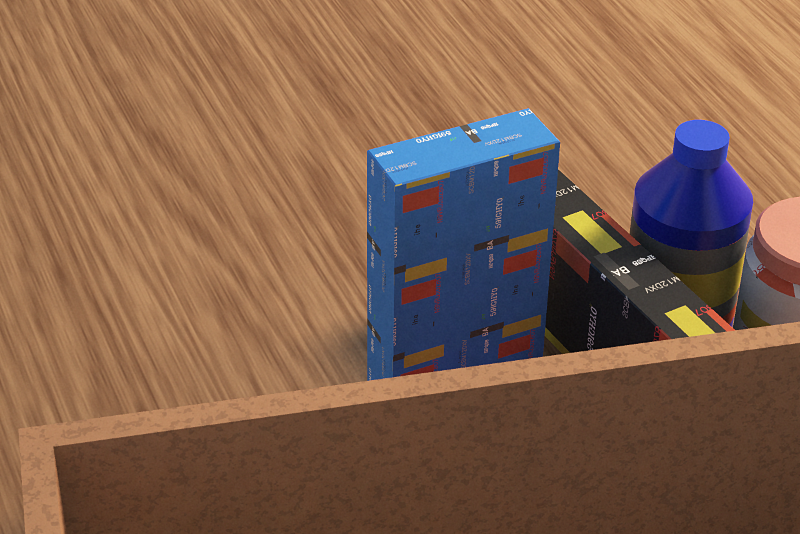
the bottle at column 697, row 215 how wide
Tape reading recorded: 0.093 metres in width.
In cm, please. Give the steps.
Physical size ≈ 9.3 cm (given)
There's nothing to calculate: the width is 9.3 cm.
